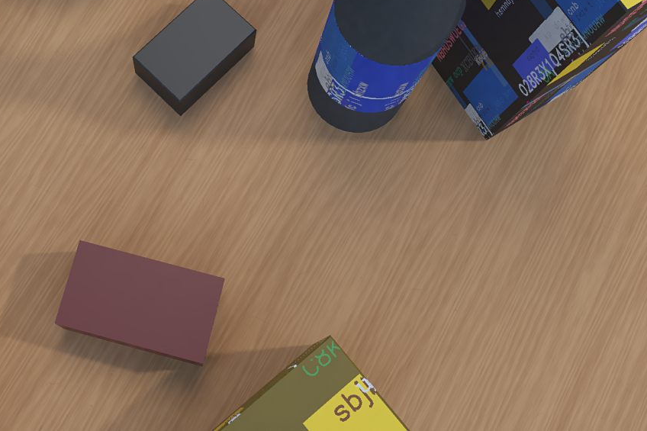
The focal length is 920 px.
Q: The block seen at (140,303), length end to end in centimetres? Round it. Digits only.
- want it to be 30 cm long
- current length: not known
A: 8
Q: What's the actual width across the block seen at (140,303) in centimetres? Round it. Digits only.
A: 5
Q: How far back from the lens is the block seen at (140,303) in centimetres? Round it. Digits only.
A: 50
